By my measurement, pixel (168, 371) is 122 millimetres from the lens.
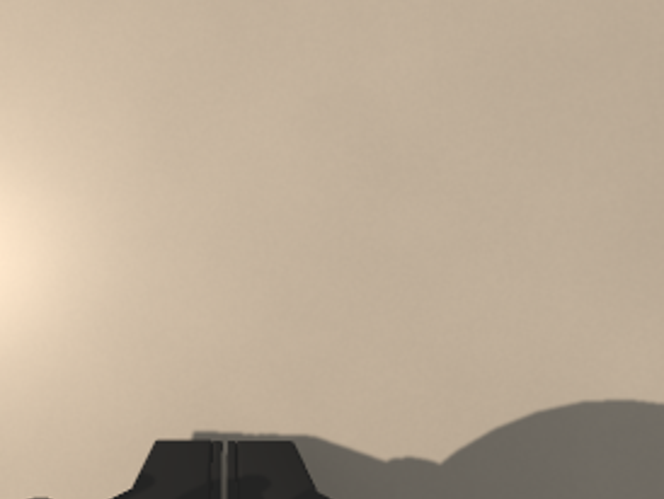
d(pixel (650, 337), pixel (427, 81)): 49 millimetres
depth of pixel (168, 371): 122 millimetres
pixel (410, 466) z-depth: 122 millimetres
